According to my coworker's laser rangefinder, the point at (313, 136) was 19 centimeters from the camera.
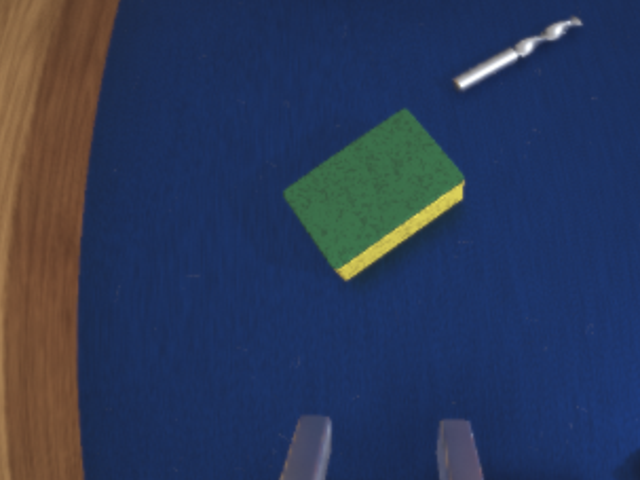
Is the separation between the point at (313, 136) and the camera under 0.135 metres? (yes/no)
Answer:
No.
